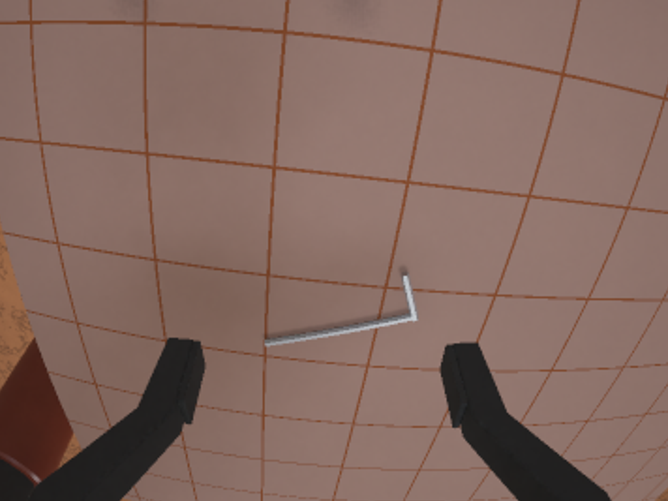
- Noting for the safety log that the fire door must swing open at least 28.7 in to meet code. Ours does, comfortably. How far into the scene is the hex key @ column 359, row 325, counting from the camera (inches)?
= 9.5
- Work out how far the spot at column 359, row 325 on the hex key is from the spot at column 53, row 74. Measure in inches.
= 7.4
